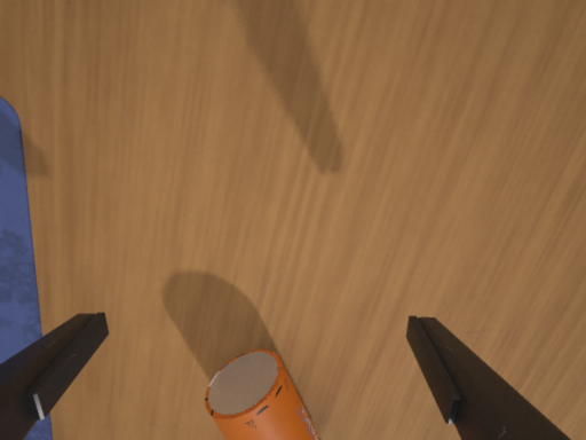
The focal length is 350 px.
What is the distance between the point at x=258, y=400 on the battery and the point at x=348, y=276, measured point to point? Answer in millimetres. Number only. 57
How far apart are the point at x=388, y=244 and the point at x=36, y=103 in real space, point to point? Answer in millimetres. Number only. 134
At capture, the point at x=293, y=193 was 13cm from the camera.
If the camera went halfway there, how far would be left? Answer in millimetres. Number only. 65
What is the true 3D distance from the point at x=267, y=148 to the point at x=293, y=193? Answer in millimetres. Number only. 19
